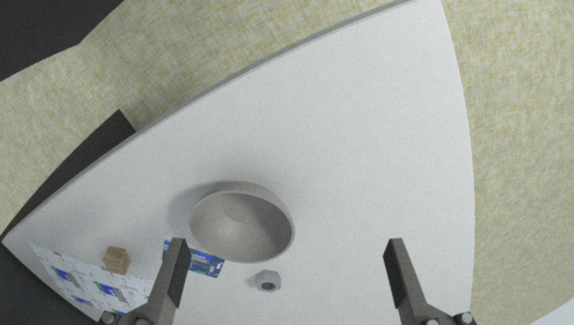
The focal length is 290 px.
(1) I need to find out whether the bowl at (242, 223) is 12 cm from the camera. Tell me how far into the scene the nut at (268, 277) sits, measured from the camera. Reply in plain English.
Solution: The camera is separated from the nut at (268, 277) by 36.7 cm.
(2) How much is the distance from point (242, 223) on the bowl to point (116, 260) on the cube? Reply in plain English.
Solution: As the crow flies, point (242, 223) on the bowl to point (116, 260) on the cube is 20.7 cm.
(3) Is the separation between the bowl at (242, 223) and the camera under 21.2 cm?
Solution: nope
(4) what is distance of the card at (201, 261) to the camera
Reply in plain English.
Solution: The distance between the lens and the card at (201, 261) is 37.1 cm.
